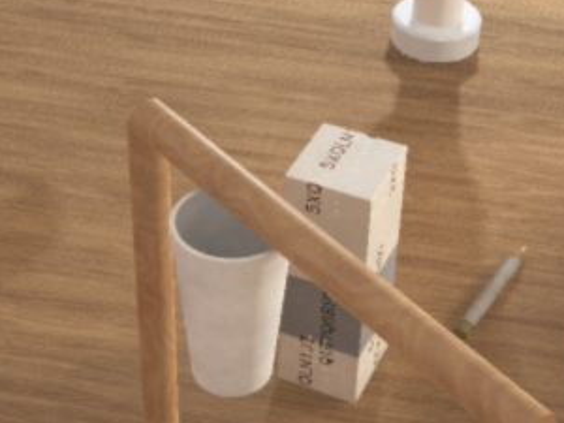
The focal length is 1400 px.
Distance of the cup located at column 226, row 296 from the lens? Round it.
75 centimetres from the camera.
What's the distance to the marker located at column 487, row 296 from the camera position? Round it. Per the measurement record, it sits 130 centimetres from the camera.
It's 130 centimetres, as stated.
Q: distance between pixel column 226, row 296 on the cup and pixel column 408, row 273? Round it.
I get 56 centimetres.
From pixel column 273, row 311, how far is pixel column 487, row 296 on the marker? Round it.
I get 51 centimetres.
